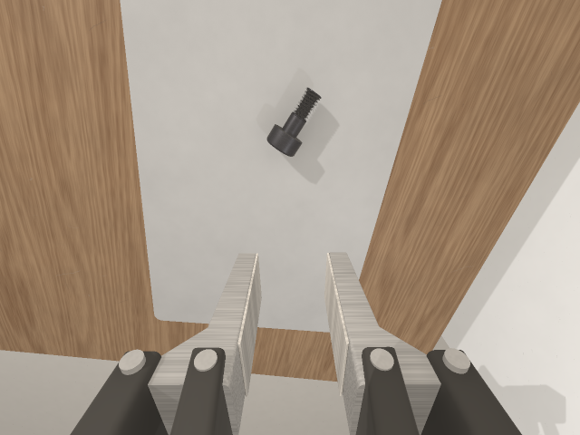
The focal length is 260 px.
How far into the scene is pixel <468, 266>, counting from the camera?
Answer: 418 mm
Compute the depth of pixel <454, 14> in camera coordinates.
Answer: 278 mm
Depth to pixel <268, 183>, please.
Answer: 349 mm
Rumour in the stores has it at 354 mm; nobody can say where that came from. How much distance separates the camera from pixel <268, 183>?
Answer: 349 mm
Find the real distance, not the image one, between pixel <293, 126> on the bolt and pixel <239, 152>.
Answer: 79 mm
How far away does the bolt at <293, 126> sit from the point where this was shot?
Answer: 293 mm
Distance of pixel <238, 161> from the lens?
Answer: 336 mm
